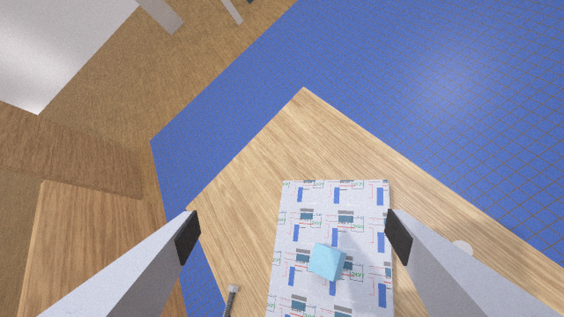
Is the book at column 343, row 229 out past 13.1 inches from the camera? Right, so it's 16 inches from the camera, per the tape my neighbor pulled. yes
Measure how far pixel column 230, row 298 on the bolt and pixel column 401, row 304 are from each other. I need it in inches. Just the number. 13.1
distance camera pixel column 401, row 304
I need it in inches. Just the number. 14.4
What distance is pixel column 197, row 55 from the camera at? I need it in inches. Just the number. 110.7
